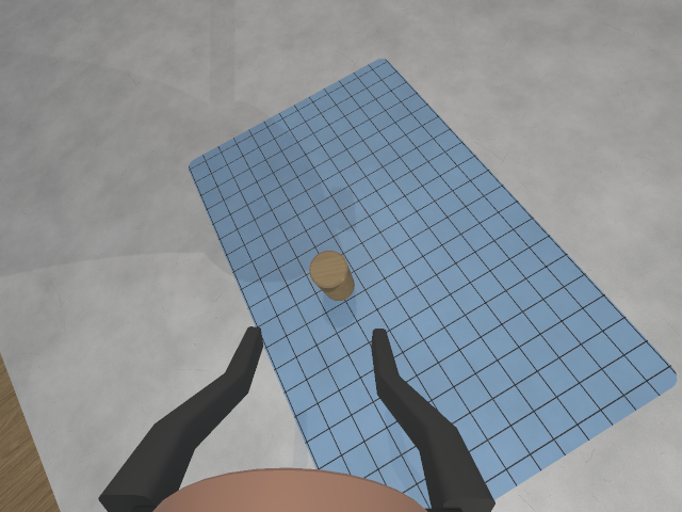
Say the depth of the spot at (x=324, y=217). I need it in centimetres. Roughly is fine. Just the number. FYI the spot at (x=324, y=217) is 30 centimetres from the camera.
30

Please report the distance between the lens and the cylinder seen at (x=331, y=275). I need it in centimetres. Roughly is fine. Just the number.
22

